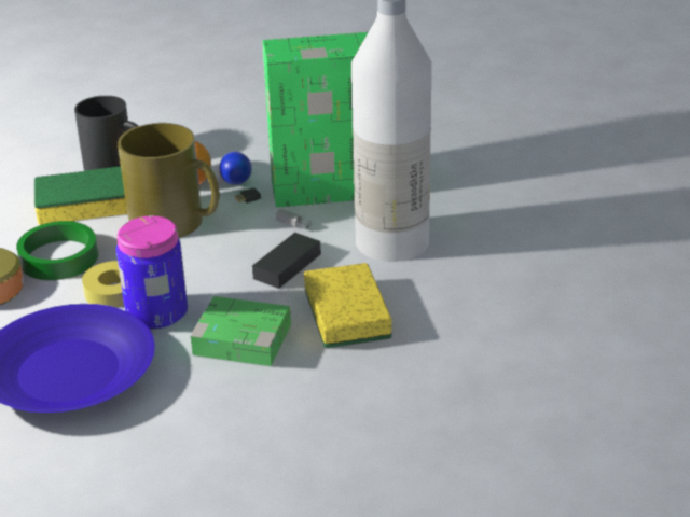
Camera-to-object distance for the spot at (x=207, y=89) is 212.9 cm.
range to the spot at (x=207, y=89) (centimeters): 212.9
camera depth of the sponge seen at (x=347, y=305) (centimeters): 156.2
